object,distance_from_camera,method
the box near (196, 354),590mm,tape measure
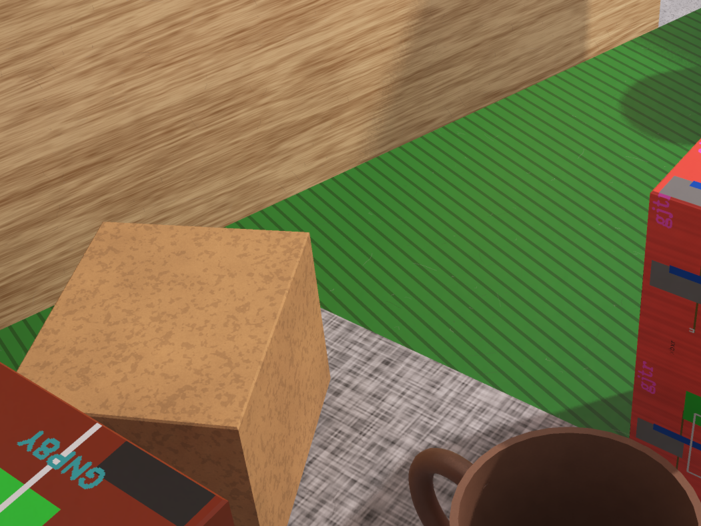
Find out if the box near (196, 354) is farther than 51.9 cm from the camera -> Yes
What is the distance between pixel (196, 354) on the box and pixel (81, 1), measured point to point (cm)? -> 53.5 cm
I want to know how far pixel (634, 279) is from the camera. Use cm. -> 78.4 cm
